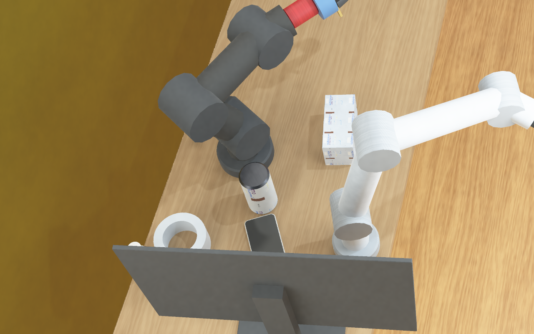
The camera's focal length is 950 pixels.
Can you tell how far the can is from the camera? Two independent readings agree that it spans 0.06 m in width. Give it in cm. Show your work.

True size ≈ 6.0 cm (your figure)
Endpoints: (244, 192), (272, 183)
Apparent size = √((272 − 244)² + (192 − 183)²) = 29 px
Distance from the camera = focal length × true size ÷ apparent size = 950 × 6.0 ÷ 29 = 196.6 cm
